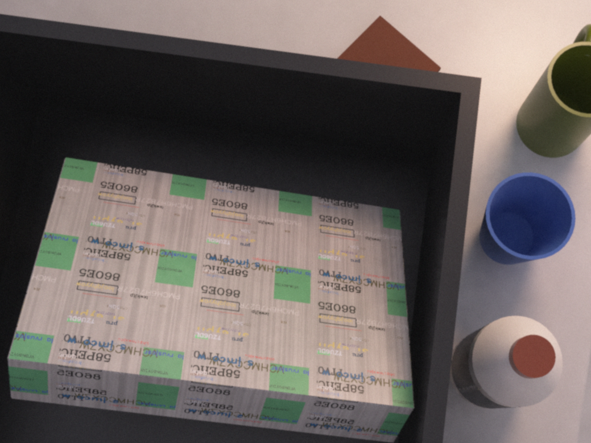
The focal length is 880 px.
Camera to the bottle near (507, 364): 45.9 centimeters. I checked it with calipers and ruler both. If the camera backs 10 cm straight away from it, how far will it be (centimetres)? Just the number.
55.9
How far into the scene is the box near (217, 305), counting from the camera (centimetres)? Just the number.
47.6
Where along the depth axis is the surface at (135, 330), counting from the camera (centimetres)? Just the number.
45.6
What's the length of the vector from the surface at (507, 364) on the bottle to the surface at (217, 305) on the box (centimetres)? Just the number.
15.8
